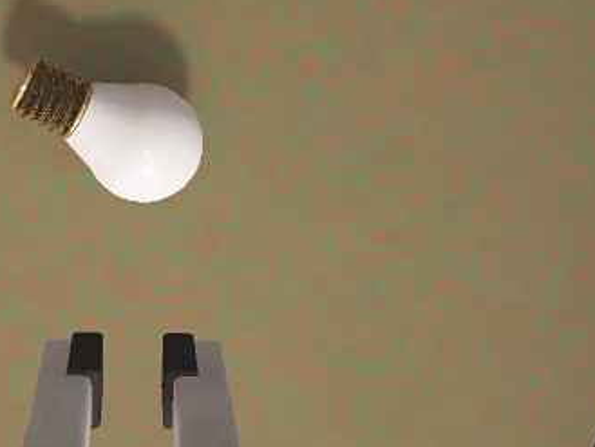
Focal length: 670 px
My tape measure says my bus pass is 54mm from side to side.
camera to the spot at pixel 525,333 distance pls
Somewhere near 426mm.
